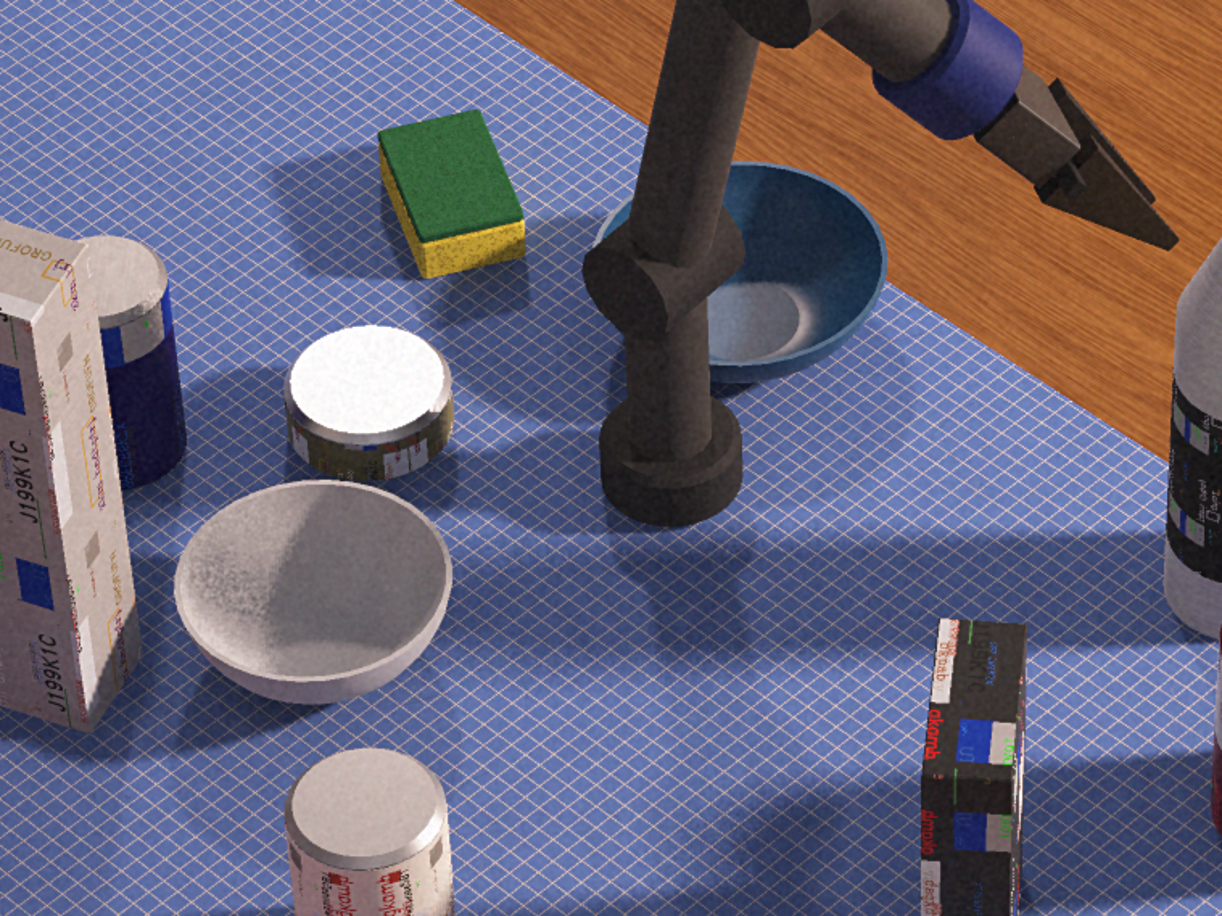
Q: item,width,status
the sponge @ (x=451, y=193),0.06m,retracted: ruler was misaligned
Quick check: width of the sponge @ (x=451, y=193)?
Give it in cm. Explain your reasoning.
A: Distance ≈ 316.7 cm
Opposite edges: (397, 215), (504, 172)
Apparent size = √((504 − 397)² + (215 − 172)²) = 115 px
Focal length ≈ 6080 px
Actual size = distance × apparent size ÷ focal length = 316.7 × 115 ÷ 6080 = 6.0 cm
